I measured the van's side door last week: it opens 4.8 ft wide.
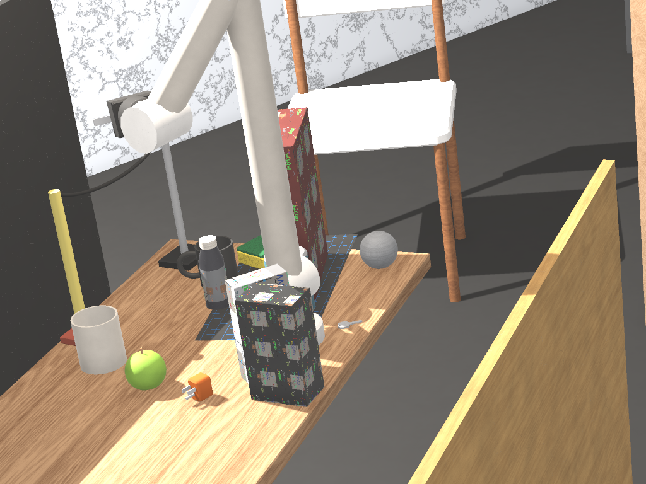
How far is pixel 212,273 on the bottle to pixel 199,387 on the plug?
1.1 ft or so.
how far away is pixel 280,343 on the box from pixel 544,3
roughly 13.7 ft
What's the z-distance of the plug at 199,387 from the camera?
Looks like 7.9 ft.
